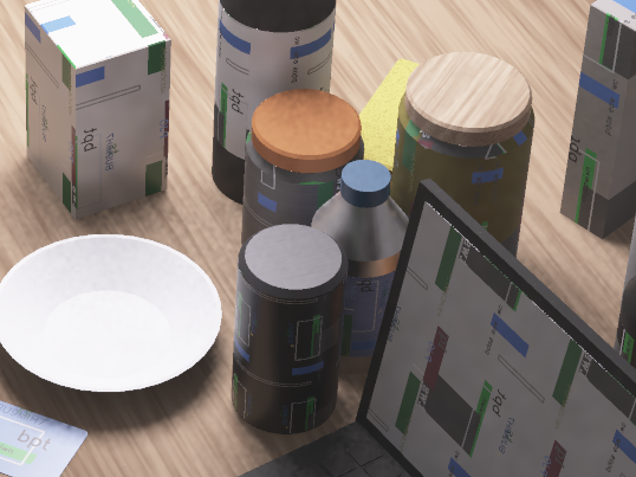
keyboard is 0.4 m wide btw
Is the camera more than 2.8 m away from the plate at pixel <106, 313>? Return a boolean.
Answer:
false
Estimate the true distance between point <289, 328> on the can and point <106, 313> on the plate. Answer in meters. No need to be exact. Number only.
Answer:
0.2
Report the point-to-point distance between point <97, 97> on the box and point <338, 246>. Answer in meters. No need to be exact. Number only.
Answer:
0.2
